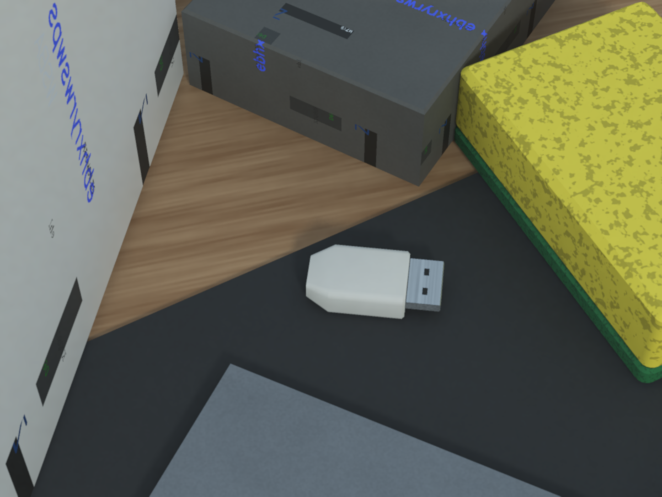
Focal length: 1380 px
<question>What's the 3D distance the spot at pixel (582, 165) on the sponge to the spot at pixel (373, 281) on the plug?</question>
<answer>60 millimeters</answer>
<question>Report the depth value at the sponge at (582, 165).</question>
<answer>348 millimeters</answer>
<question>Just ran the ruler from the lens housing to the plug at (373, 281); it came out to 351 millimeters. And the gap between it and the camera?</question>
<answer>351 millimeters</answer>
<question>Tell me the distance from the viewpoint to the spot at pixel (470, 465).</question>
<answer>324 millimeters</answer>
